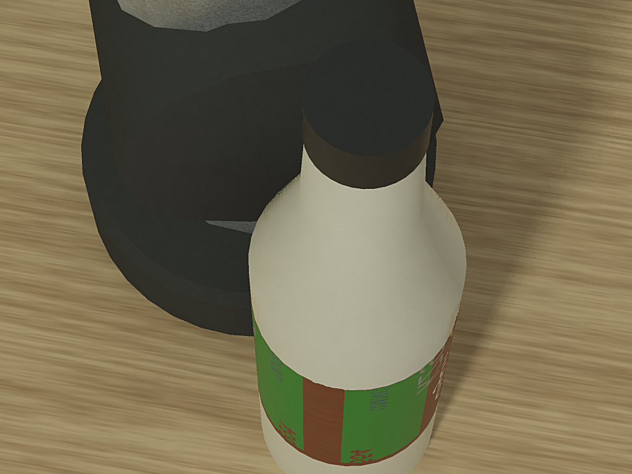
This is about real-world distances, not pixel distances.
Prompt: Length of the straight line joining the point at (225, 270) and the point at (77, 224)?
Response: Approx. 7.4cm.

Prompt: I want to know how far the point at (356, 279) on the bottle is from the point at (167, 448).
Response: Approx. 18cm.

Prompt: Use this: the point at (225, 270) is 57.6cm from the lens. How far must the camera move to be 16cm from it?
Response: 41.6cm.

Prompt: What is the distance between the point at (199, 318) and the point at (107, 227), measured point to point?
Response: Approx. 4.5cm.

